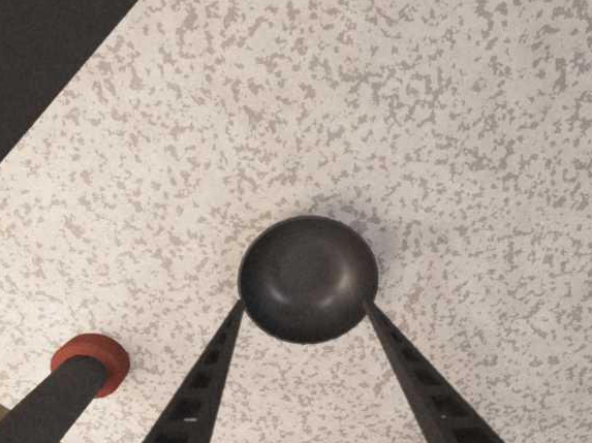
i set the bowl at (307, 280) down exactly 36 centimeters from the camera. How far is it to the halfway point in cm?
18 cm
